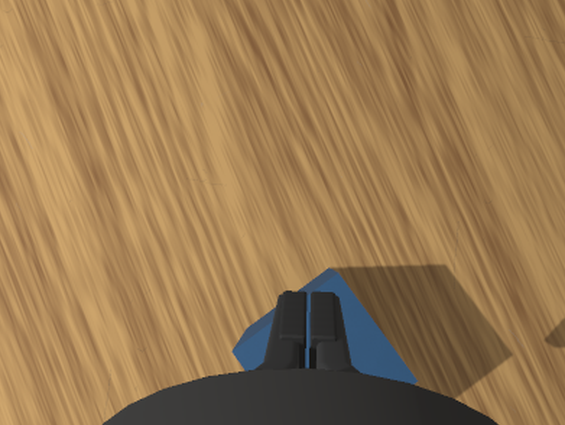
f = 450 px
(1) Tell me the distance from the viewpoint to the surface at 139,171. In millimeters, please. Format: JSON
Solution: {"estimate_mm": 271}
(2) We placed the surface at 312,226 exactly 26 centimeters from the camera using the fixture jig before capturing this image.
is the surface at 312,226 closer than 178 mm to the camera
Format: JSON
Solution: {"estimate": false}
